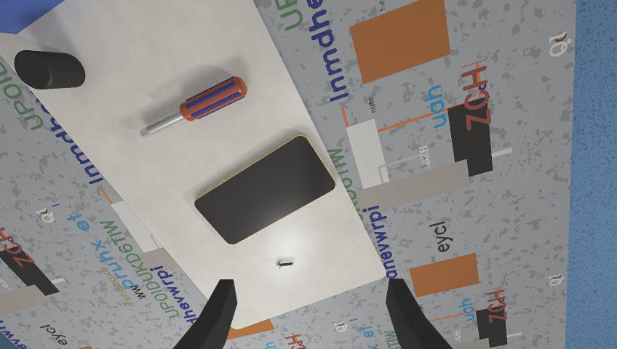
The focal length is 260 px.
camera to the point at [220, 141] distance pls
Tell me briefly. Close to 278 mm.
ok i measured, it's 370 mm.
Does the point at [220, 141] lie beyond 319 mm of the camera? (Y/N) Y.
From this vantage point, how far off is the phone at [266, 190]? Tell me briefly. 385 mm.
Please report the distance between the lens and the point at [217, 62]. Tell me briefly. 331 mm.
